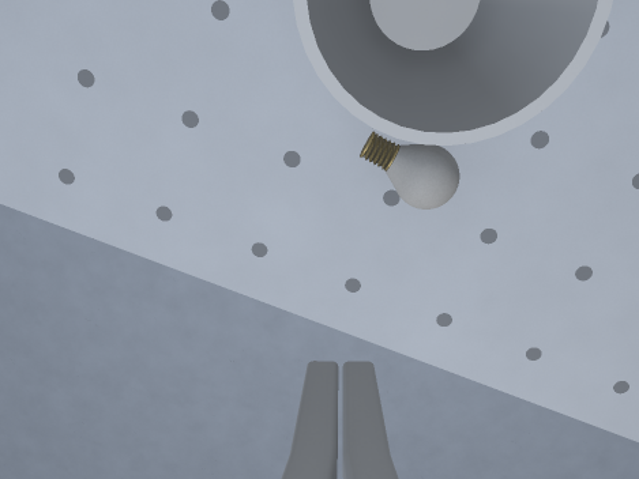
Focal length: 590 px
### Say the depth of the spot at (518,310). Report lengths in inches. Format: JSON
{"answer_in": 10.4}

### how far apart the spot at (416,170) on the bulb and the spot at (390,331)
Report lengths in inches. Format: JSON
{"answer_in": 3.5}

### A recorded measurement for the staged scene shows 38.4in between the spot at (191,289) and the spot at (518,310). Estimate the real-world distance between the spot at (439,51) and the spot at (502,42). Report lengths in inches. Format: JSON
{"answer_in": 1.8}

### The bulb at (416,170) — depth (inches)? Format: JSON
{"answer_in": 8.7}

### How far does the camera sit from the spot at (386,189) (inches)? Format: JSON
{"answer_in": 9.8}

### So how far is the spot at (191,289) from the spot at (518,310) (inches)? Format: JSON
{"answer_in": 38.4}

